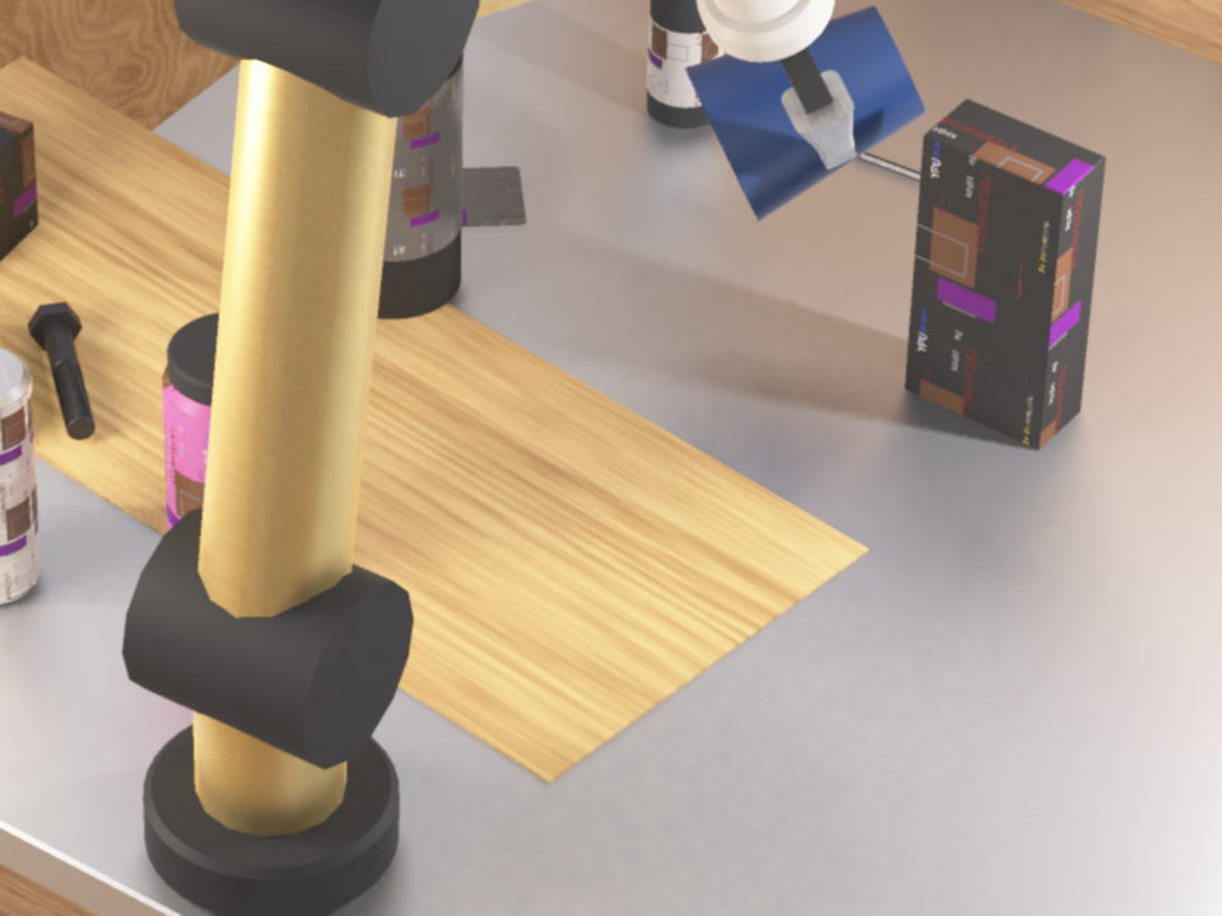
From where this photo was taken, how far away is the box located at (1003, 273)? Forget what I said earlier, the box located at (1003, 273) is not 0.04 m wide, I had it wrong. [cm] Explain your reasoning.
Physical size ≈ 9.4 cm
Edge pixels: (914, 265), (1092, 283)
Apparent size = √((1092 - 914)² + (283 - 265)²) = 179 px
Focal length ≈ 5430 px
Distance from the camera = focal length × physical size / apparent size = 5430 × 9.4 / 179 = 285.2 cm
